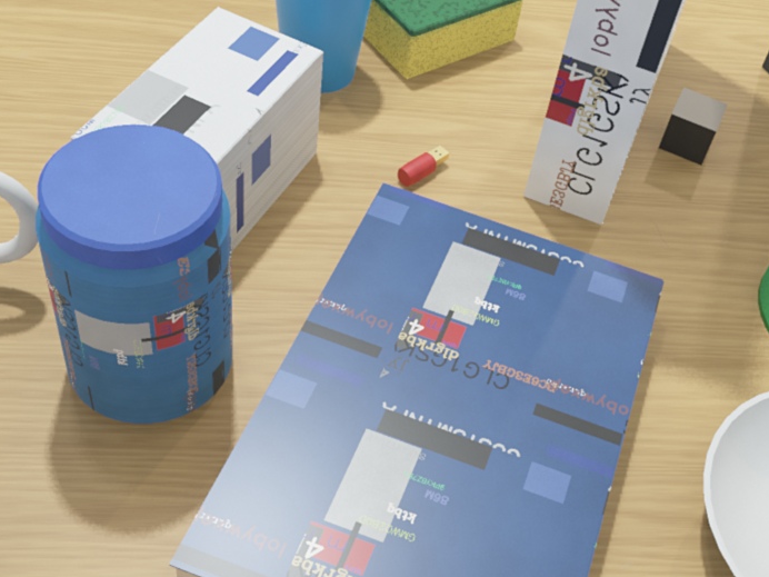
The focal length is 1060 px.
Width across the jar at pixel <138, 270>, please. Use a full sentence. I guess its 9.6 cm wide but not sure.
The width across the jar at pixel <138, 270> works out to 7.3 cm.
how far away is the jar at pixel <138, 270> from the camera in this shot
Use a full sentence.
The jar at pixel <138, 270> sits 41.8 cm from the camera.
